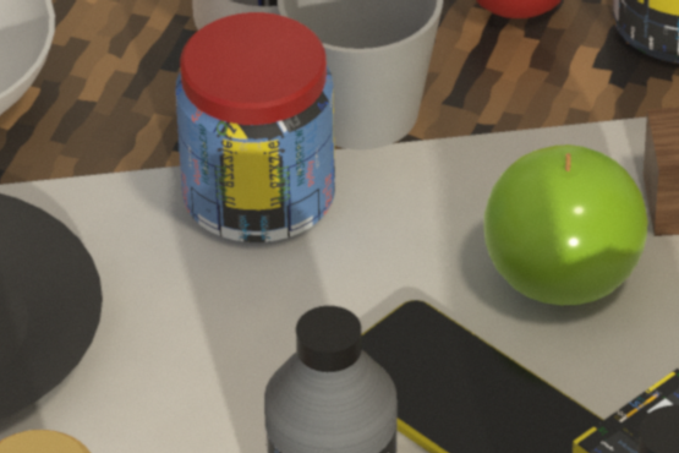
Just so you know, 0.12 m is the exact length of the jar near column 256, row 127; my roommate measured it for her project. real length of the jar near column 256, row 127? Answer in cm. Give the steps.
True size ≈ 12.0 cm (as stated)
Answer: 12.0 cm
